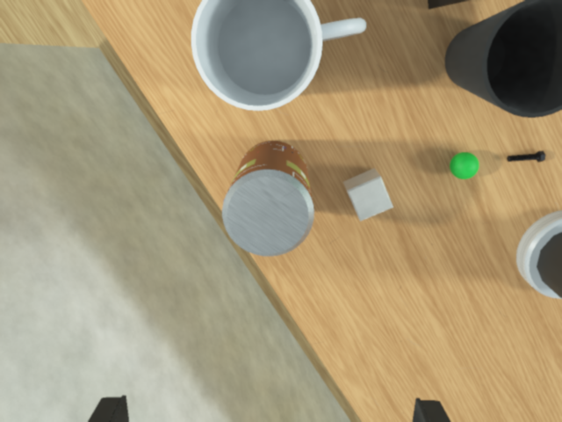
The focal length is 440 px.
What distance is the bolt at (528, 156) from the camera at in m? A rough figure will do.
The bolt at (528, 156) is at a depth of 0.41 m.

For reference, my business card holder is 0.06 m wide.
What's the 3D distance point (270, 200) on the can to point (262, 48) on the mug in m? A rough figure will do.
The Euclidean distance from point (270, 200) on the can to point (262, 48) on the mug measures 0.16 m.

